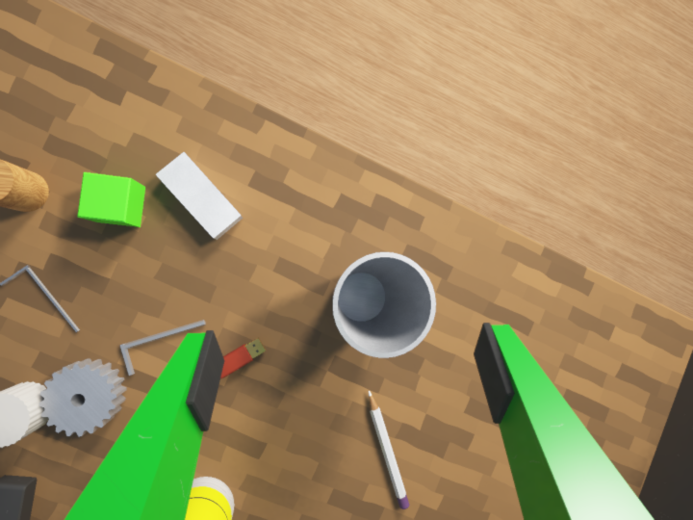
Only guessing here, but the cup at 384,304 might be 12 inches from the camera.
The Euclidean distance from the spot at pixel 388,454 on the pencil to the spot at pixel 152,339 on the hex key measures 8.3 inches.
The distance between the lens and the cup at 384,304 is 13.6 inches.
